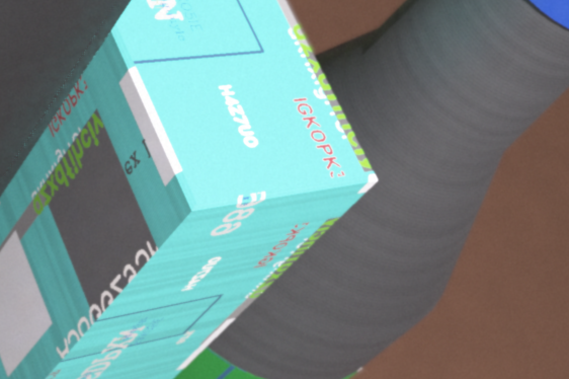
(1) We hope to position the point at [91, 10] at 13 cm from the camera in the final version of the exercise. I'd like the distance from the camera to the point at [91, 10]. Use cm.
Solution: Roughly 15 cm.
